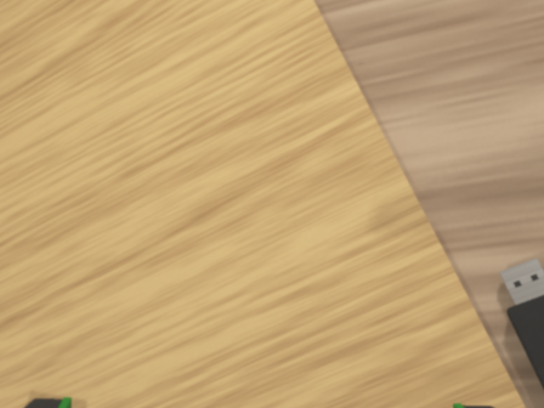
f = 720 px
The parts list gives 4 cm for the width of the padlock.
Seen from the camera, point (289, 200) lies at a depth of 27 cm.
